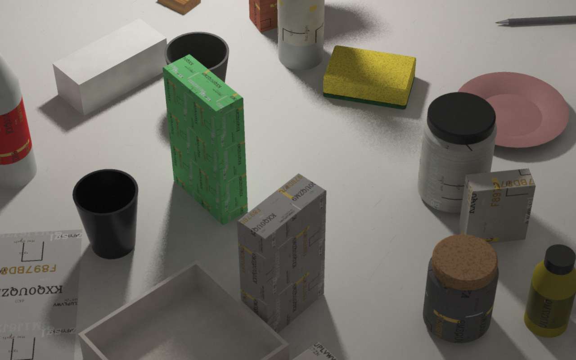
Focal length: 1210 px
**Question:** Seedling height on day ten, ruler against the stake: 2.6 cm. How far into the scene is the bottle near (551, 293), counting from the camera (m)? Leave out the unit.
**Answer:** 1.23

